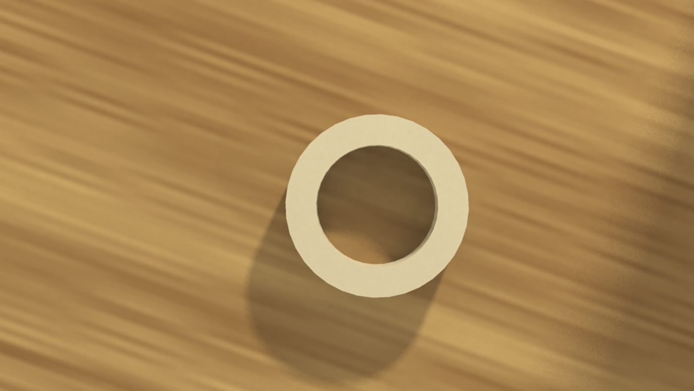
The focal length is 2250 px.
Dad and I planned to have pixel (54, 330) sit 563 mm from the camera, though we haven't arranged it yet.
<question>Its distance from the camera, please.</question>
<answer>608 mm.</answer>
